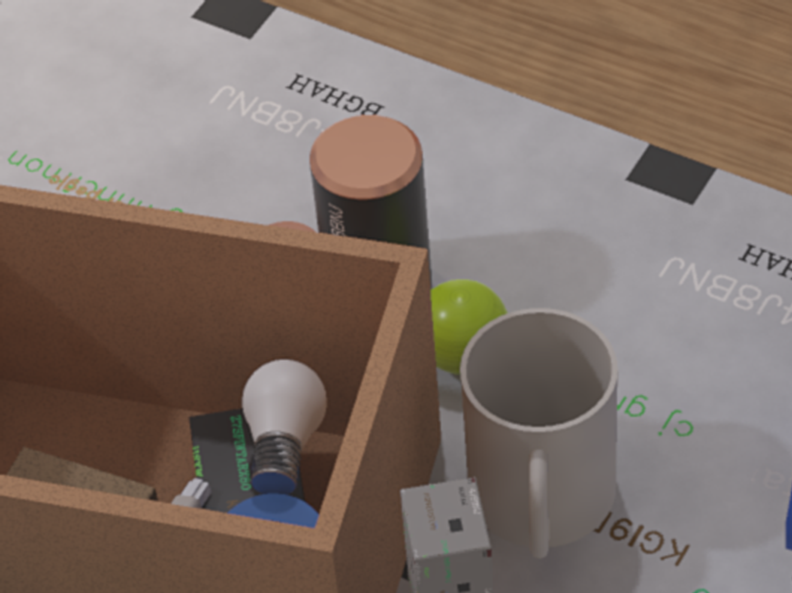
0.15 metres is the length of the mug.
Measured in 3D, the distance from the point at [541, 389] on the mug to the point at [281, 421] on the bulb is 0.18 metres.
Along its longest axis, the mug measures 0.15 metres.
